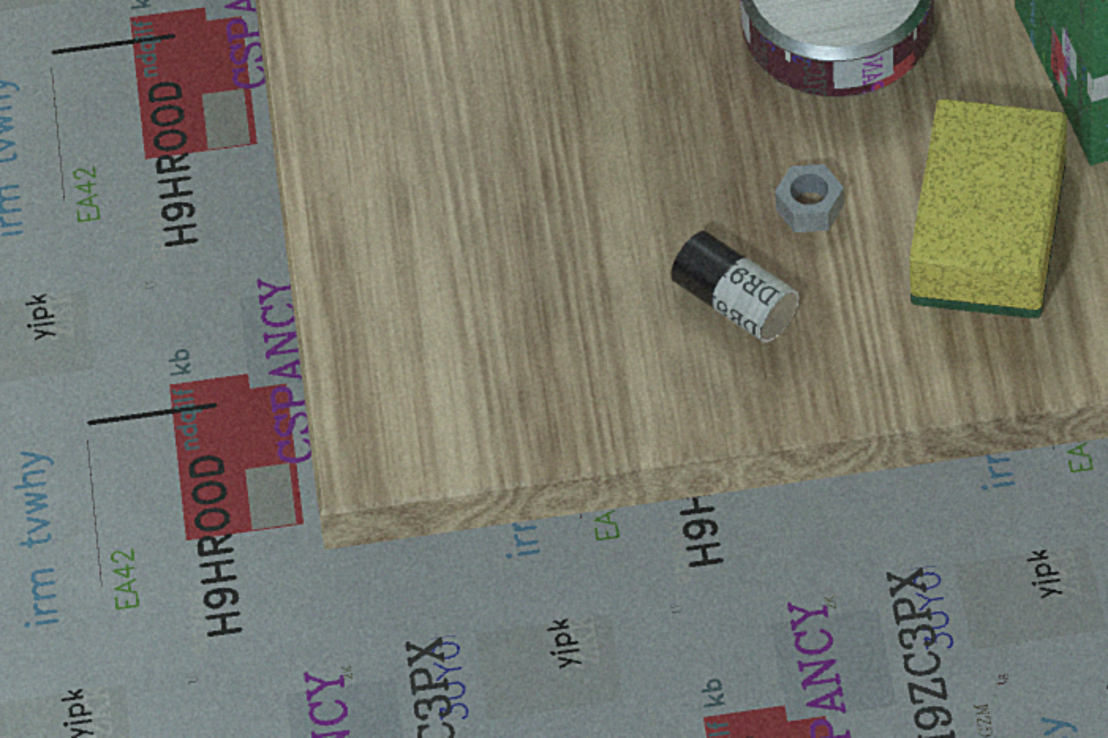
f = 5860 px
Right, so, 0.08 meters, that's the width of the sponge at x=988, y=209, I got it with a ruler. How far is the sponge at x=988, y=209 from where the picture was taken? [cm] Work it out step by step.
Actual size = 8.0 cm (from the question)
Opposite edges: (920, 197), (1056, 219)
Apparent size = sqrt((1056 - 920)^2 + (219 - 197)^2) = 138 px
Distance = focal length * actual size / apparent size = 5860 * 8.0 / 138 = 339.7 cm
